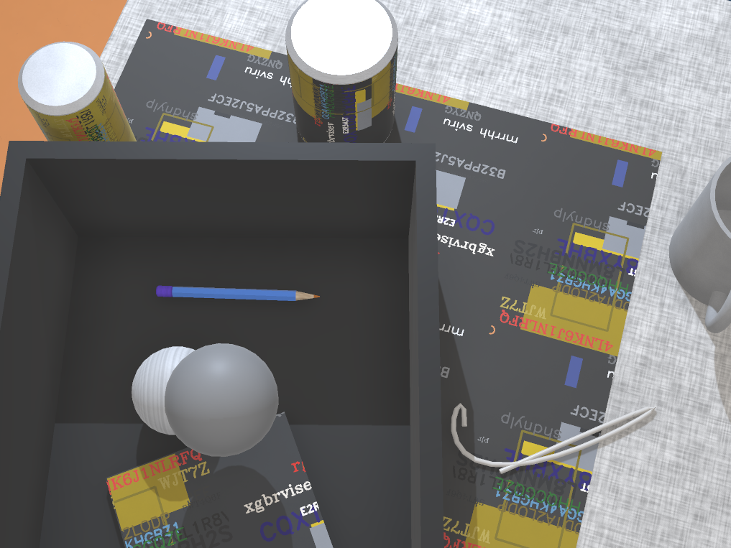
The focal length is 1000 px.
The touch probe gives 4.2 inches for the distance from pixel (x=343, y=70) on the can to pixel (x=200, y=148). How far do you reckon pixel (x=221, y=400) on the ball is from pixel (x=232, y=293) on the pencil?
5.6 inches
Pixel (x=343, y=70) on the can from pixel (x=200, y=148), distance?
4.2 inches
